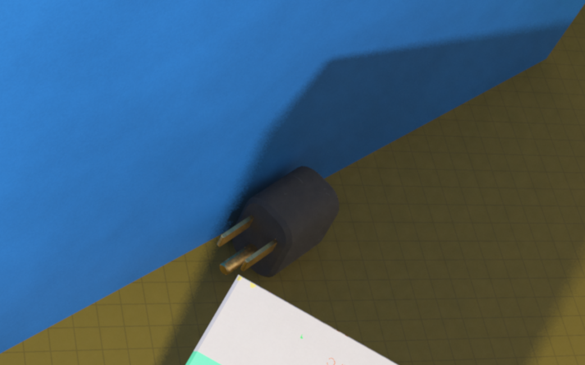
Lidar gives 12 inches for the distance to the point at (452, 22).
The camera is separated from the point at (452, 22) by 12 inches.
